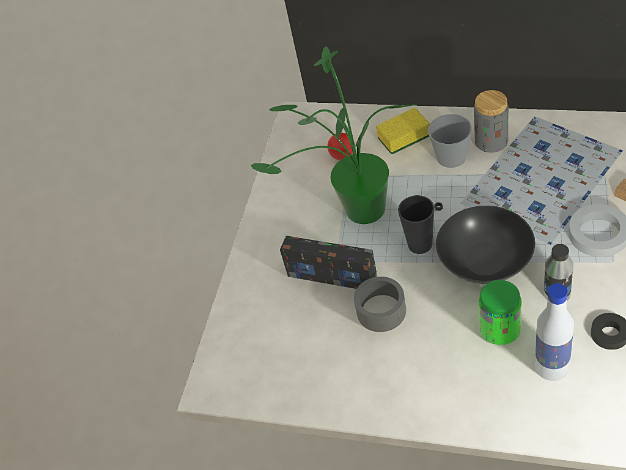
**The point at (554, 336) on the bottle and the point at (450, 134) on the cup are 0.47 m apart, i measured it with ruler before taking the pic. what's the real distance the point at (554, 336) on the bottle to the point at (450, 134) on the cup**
Straight line: 0.47 m.

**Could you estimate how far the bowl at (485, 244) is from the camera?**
That's 1.38 m.

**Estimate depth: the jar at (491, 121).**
The depth is 1.44 m.

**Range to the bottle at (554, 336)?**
It's 1.14 m away.

